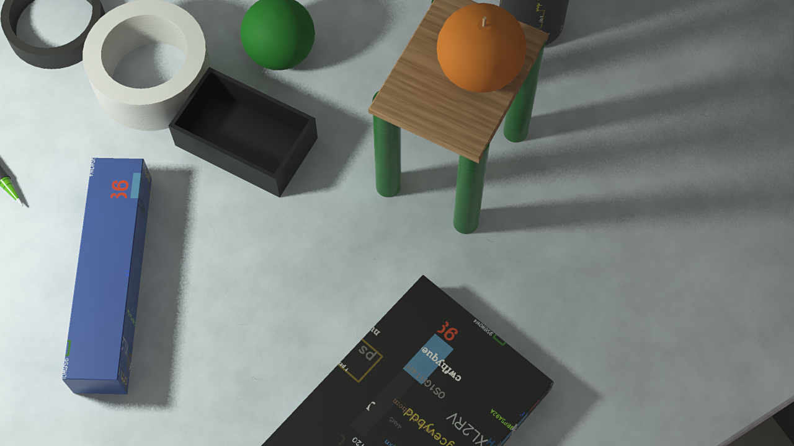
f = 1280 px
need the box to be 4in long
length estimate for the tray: 5in.
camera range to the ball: 44in.
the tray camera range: 45in.
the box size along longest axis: 8in.
